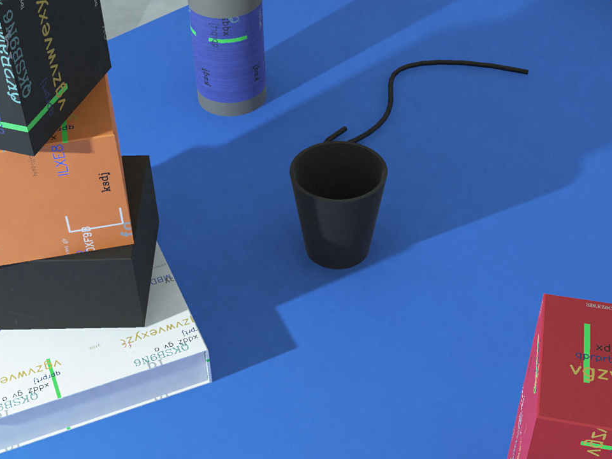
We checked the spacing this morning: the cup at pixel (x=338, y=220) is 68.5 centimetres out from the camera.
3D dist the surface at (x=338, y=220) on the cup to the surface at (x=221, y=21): 23.1 centimetres
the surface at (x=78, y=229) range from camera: 58.9 centimetres
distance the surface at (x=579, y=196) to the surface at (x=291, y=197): 23.3 centimetres
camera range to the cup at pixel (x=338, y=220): 68.5 centimetres
